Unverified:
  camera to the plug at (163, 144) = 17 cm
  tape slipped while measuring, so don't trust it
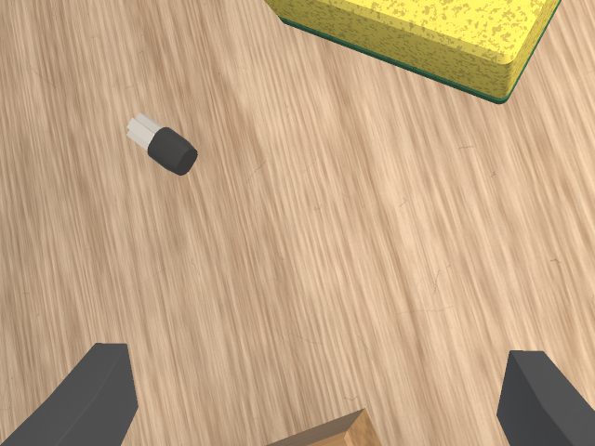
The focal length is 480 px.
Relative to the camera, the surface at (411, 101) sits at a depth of 17.8 cm.
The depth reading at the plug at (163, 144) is 20.3 cm.
